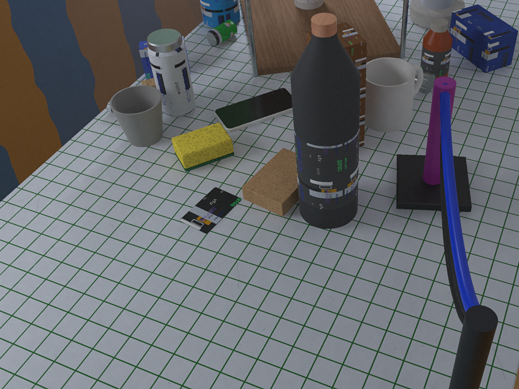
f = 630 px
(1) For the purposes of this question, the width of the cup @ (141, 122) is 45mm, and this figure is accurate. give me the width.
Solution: 45mm.
